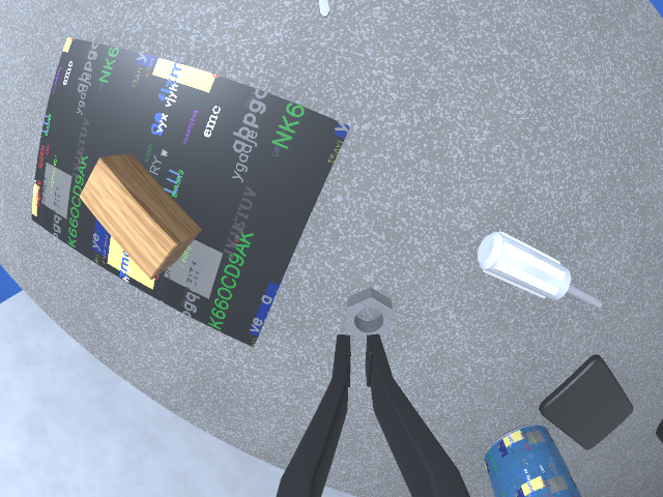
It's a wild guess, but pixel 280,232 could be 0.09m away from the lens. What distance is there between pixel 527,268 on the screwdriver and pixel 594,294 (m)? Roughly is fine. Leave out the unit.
0.09

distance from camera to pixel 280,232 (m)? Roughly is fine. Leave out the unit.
0.16

